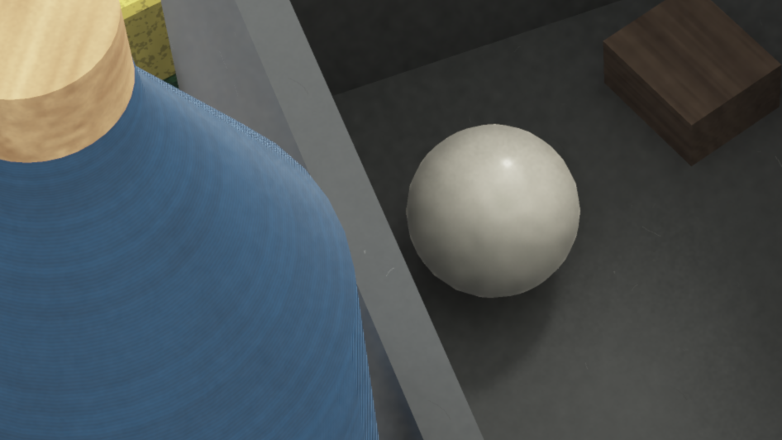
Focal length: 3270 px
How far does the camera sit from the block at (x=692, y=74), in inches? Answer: 32.7 in
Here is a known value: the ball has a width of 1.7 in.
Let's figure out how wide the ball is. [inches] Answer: 1.7 in
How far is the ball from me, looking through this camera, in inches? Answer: 31.9 in
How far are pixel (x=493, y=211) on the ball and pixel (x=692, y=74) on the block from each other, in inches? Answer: 3.1 in
